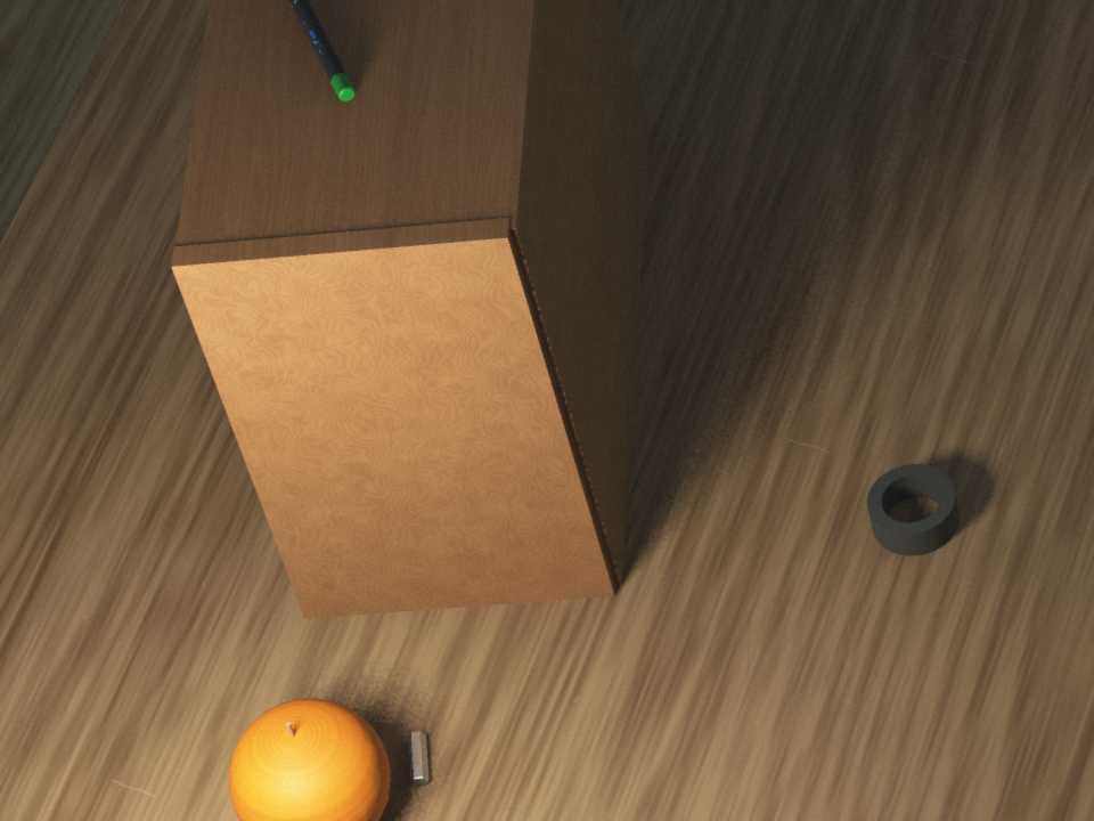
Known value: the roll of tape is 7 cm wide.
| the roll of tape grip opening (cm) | 7 |
